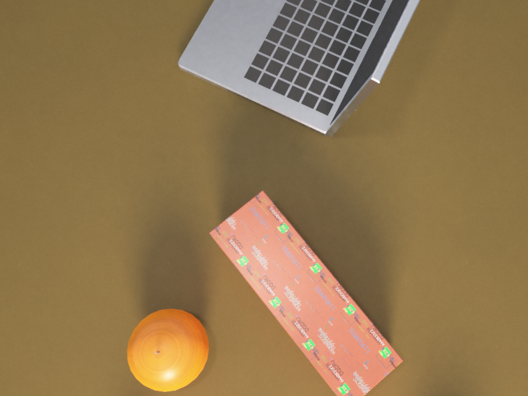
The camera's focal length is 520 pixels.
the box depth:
50.5 cm.
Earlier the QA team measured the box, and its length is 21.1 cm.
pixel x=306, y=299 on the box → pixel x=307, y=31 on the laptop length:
32.4 cm.
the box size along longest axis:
21.1 cm.
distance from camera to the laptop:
63.1 cm.
